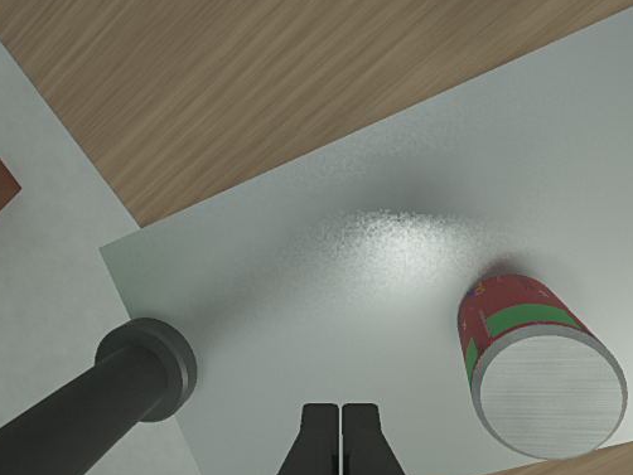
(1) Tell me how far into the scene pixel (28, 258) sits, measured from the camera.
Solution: About 1.516 m.
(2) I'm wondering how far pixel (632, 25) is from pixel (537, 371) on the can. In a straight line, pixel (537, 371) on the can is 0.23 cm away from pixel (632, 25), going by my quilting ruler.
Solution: That 0.23 cm doesn't fit this picture. I'd estimate 0.23 m.
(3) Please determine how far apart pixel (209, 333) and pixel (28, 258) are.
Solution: About 1.42 m.
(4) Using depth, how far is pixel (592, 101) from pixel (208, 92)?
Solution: About 0.276 m.
